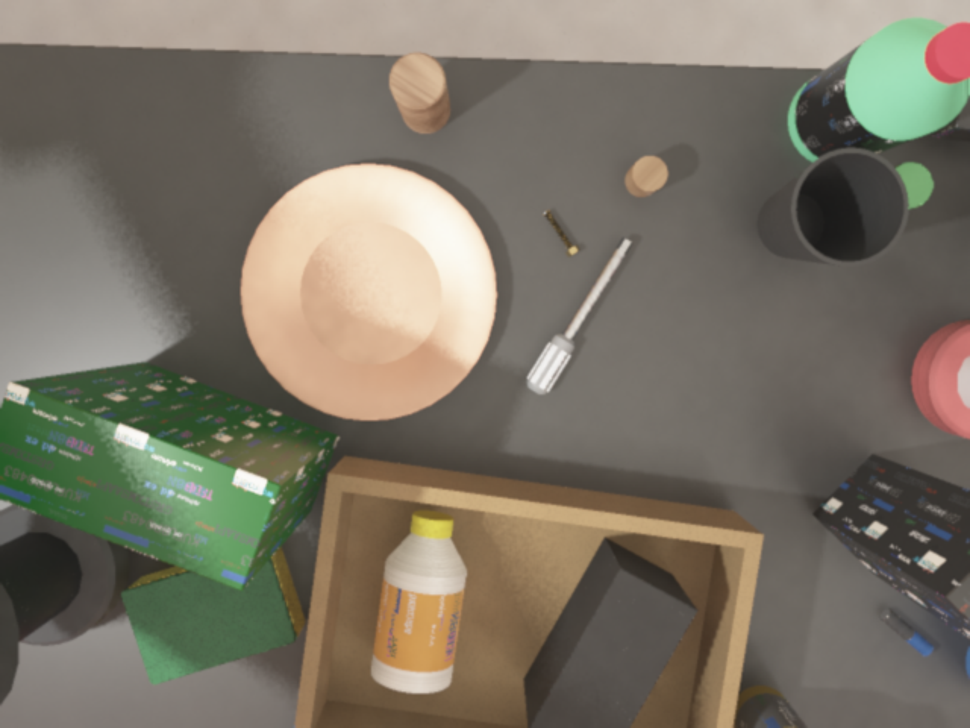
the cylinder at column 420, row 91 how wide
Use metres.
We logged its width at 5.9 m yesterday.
I think there's been a mix-up: it looks like 0.03 m, not 5.9 m.
